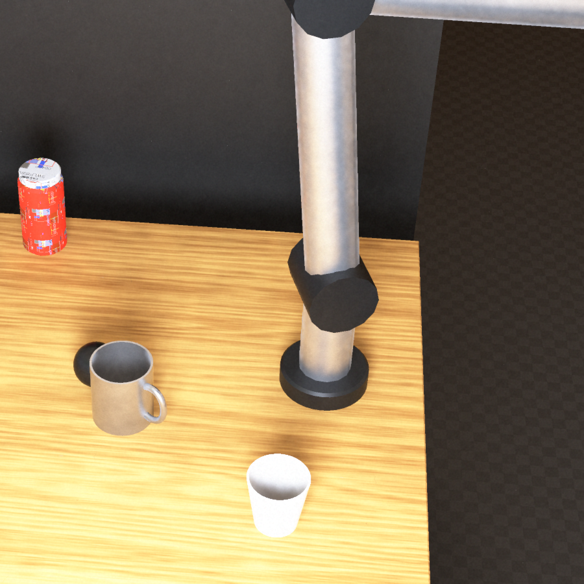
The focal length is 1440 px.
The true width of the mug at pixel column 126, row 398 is 0.09 metres.
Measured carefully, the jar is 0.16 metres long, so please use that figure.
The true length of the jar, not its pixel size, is 0.16 metres.
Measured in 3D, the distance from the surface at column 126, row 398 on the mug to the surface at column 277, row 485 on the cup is 0.24 metres.
